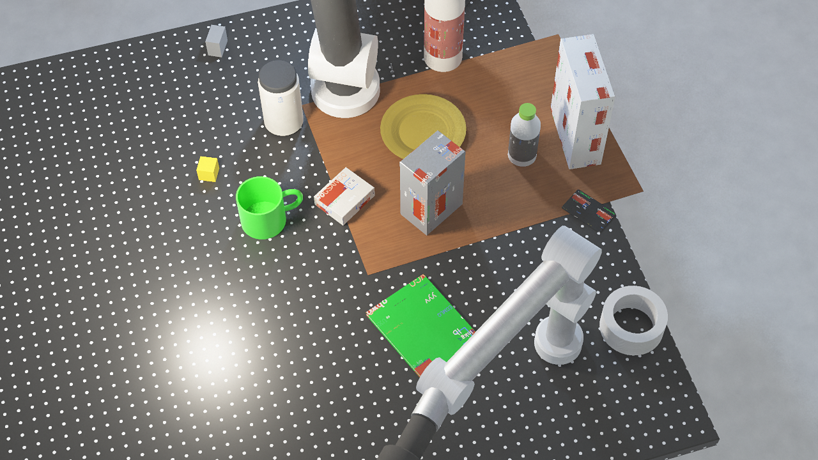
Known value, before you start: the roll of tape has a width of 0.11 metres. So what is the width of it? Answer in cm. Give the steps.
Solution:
Actual size ≈ 11.0 cm (as stated)
Answer: 11.0 cm
